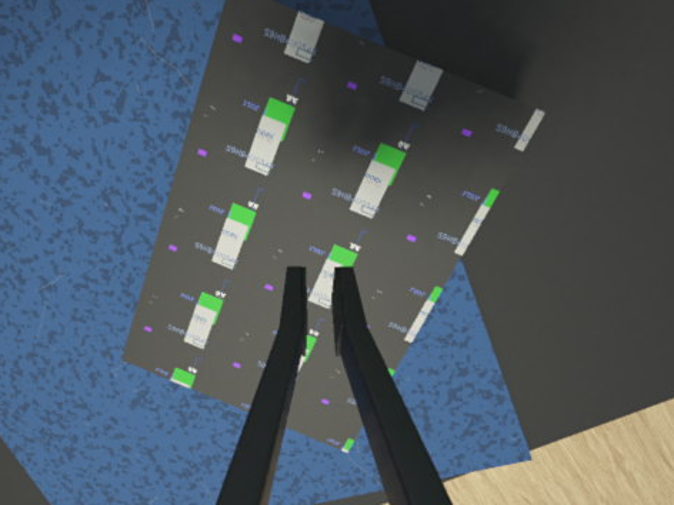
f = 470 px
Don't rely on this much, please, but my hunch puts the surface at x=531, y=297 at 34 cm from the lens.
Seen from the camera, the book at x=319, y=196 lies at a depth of 20.7 cm.
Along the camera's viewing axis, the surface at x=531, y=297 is 25.8 cm out.
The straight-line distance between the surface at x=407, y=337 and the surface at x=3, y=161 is 23.5 cm.
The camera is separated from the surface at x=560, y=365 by 27.3 cm.
